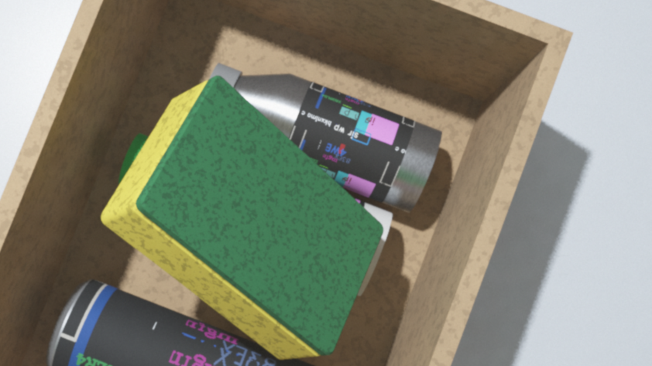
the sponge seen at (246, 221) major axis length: 5 in
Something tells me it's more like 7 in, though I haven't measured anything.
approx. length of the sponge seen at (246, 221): 5 in
